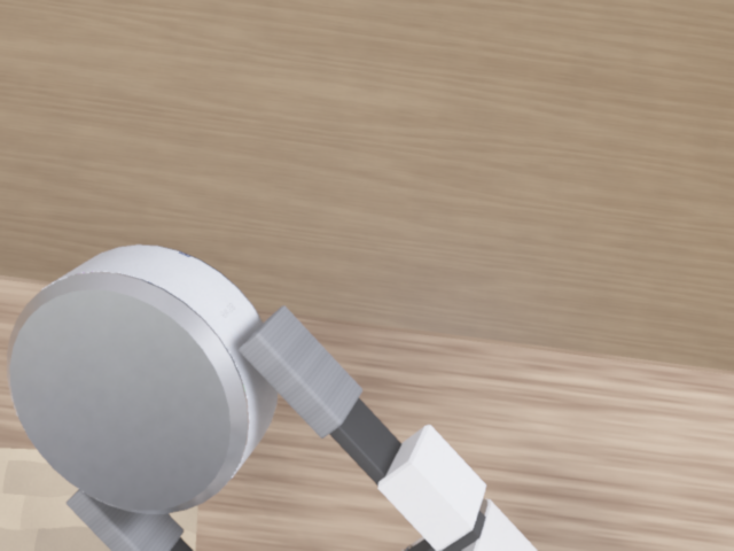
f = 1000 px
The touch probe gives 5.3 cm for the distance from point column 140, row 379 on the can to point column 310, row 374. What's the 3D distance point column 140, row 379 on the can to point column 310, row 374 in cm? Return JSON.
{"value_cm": 5.3}

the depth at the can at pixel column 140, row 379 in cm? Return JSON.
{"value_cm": 30.9}

